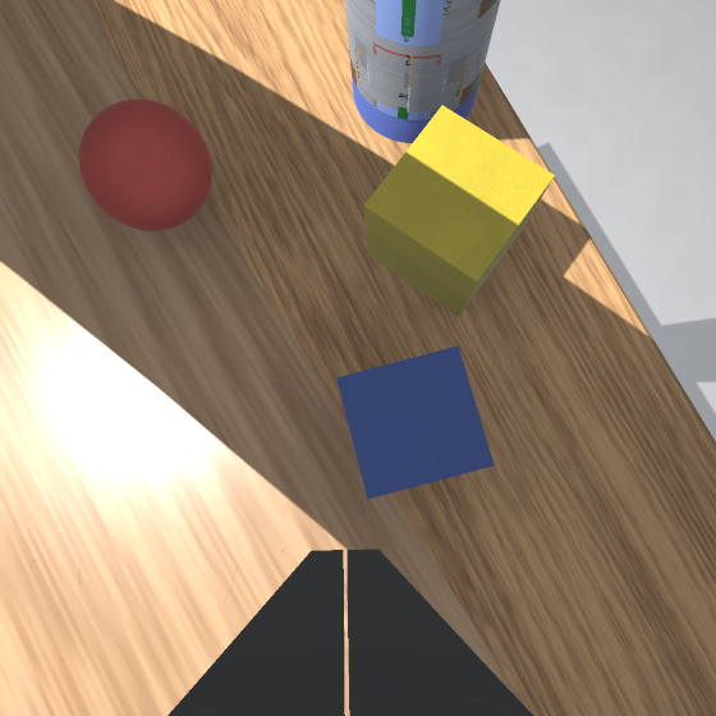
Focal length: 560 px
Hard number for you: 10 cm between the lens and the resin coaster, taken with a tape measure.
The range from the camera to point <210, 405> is 19.8 cm.
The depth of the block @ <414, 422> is 16 cm.
